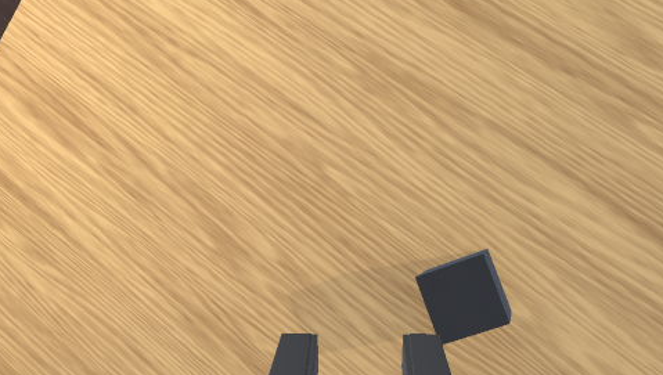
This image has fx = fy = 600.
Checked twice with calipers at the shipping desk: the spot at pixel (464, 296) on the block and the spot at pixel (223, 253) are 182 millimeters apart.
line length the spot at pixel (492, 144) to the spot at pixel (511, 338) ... 123 millimeters.
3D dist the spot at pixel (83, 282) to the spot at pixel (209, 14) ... 227 millimeters.
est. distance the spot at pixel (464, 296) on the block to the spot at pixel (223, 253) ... 182 millimeters.
